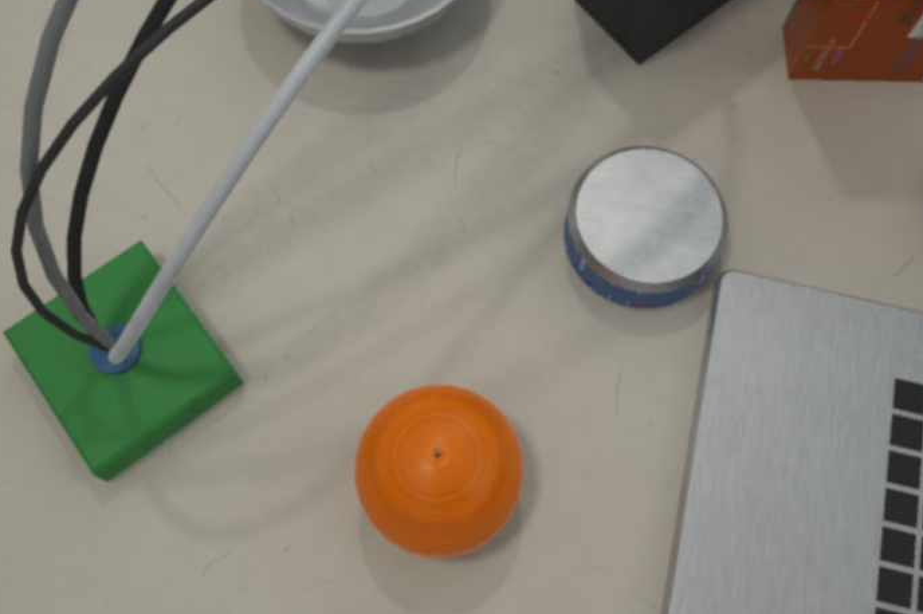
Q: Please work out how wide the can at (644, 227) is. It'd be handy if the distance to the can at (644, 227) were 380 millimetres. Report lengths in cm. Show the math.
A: Distance from the camera ≈ 54.3 cm
Endpoints: (573, 191), (716, 263)
Size in the image = sqrt((716 - 573)^2 + (263 - 191)^2) = 160 px
Focal length ≈ 1030 px
Actual size = distance from the camera * size in the image / focal length = 54.3 * 160 / 1030 = 8.4 cm
